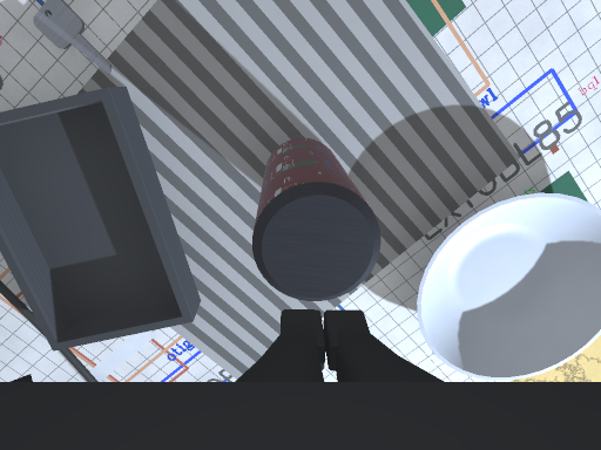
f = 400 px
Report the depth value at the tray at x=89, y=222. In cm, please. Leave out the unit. 28.7
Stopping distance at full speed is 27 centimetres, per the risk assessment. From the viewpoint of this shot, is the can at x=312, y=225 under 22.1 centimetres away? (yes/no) Yes
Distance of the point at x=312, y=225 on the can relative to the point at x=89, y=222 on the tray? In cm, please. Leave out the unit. 20.5
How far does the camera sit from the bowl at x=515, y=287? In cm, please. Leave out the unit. 32
